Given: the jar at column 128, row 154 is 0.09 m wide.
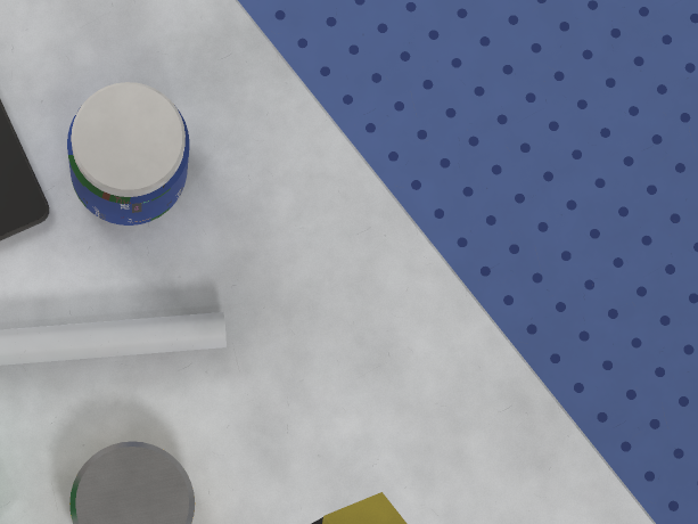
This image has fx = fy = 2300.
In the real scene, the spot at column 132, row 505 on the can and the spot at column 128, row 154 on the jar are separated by 0.27 m, point to point.
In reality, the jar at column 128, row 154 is 0.09 m wide.
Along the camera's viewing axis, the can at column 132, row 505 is 1.76 m out.
